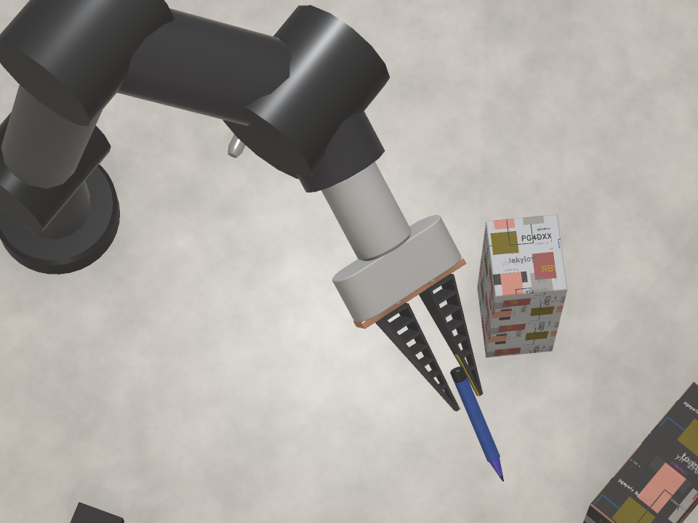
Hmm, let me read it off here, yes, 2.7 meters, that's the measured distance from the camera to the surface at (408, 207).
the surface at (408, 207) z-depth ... 2.7 meters.
